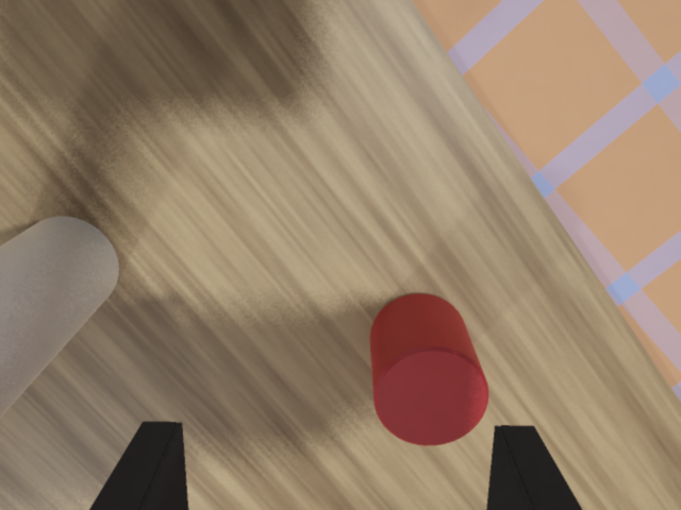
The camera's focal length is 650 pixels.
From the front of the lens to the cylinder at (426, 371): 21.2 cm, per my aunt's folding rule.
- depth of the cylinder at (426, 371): 21.2 cm
